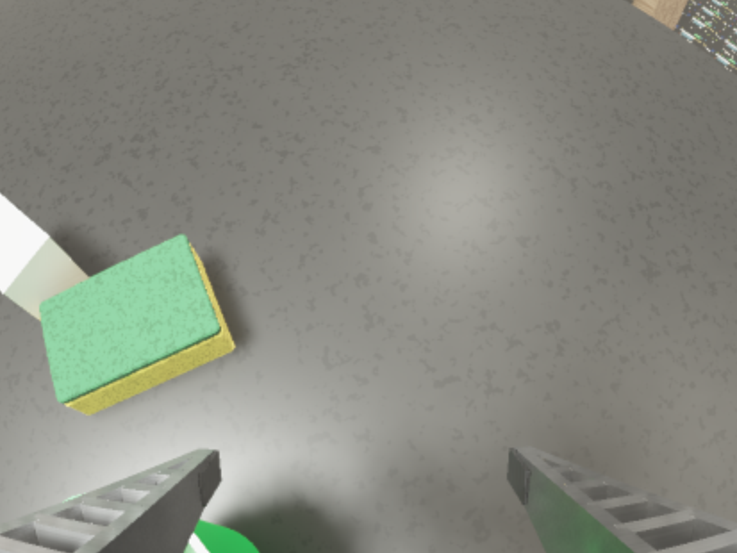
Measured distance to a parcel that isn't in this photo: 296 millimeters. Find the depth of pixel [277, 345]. Roughly 273 millimeters.
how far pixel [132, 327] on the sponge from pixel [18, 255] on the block Approximately 80 millimeters.
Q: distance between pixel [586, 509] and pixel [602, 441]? About 201 millimeters.
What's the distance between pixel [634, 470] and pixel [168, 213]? It's about 324 millimeters.
